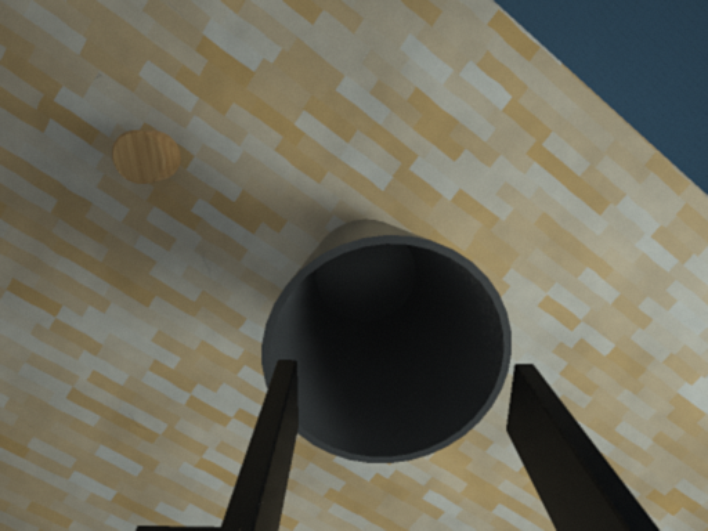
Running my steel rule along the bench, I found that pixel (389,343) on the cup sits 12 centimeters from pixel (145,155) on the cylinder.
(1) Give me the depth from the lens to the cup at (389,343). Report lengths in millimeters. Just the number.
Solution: 190
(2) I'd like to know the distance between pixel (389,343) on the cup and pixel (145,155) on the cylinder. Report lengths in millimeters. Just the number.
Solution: 120
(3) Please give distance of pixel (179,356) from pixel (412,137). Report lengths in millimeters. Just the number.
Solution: 146
